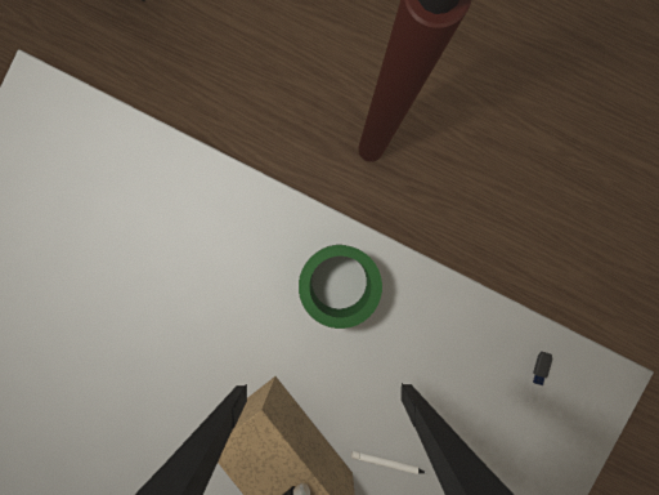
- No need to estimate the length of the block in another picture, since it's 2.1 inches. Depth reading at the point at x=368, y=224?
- Approx. 39 inches
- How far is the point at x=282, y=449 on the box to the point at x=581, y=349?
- Approx. 16.5 inches
